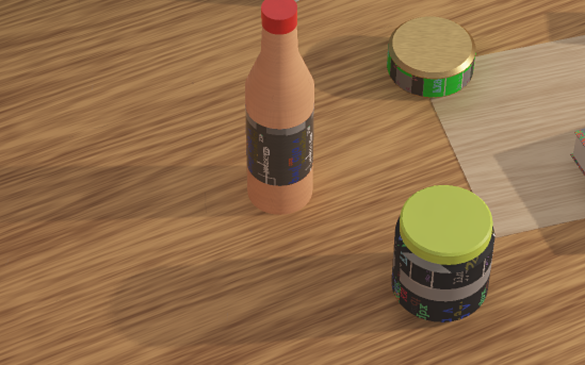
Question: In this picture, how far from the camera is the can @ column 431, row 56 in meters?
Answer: 1.71

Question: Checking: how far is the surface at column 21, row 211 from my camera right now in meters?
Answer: 1.63

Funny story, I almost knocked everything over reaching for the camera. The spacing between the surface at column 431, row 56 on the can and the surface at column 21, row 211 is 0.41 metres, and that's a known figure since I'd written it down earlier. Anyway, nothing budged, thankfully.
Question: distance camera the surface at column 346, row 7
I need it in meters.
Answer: 1.79

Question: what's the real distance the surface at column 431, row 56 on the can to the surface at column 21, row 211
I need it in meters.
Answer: 0.41

